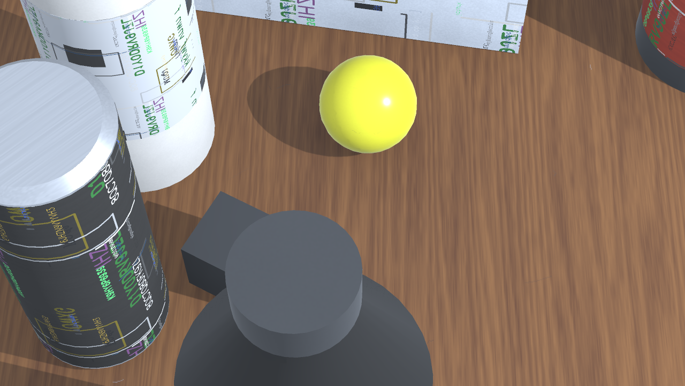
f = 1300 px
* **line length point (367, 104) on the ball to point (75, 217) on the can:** 0.153 metres
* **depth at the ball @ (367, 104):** 0.51 metres
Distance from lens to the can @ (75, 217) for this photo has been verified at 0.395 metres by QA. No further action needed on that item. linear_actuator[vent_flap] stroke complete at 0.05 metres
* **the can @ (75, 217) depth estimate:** 0.395 metres
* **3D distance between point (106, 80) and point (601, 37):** 0.226 metres
